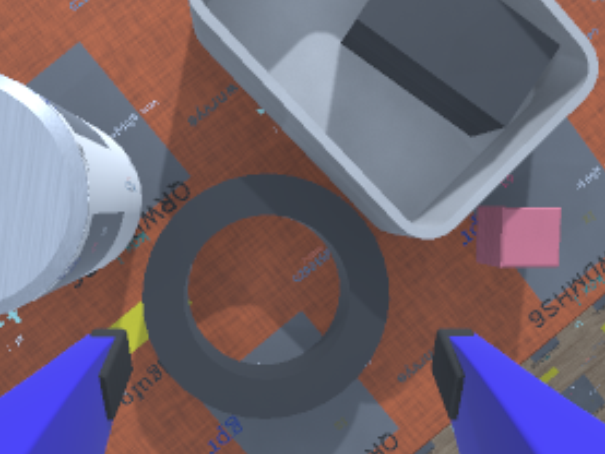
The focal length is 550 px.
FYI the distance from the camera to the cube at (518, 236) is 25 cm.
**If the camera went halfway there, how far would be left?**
12.5 cm

